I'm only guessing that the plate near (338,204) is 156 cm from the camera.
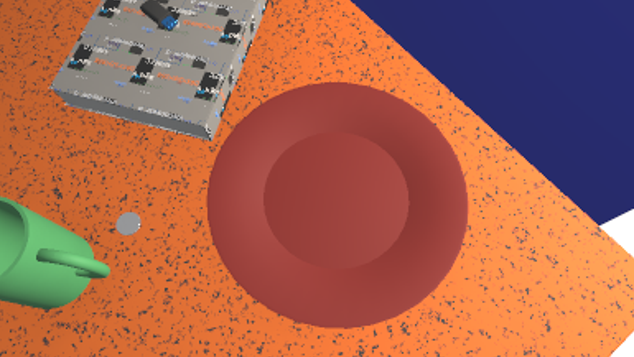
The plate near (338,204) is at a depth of 42 cm.
